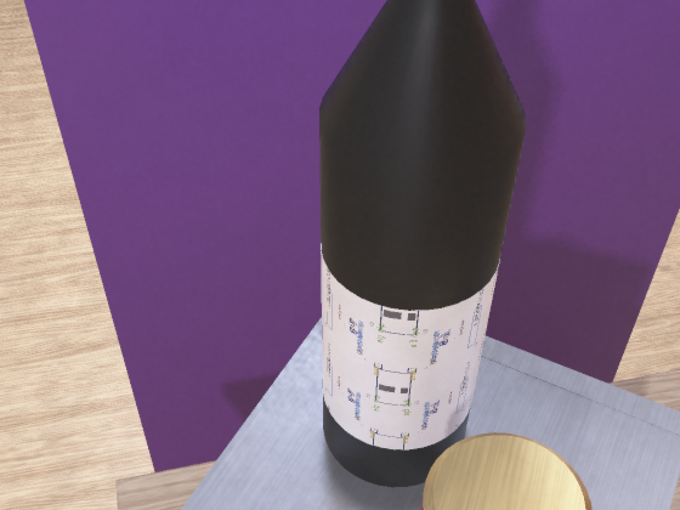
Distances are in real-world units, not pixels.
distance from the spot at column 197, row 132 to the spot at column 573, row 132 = 45.4 centimetres
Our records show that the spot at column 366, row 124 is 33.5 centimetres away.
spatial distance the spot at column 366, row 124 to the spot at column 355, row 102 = 1.1 centimetres
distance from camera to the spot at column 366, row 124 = 33.5 centimetres
